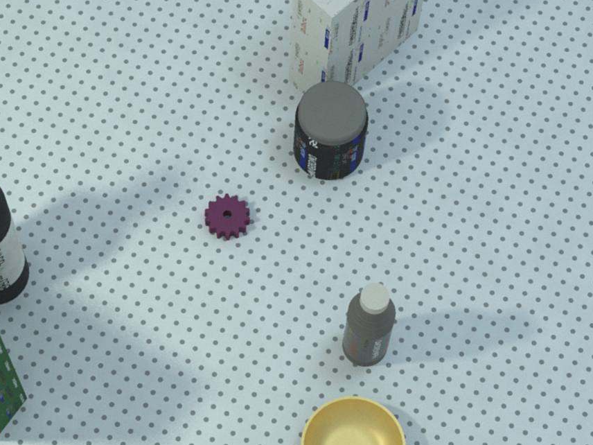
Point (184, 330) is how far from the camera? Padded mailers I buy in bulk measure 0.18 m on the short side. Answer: approx. 1.7 m
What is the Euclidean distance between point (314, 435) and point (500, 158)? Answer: approx. 0.4 m
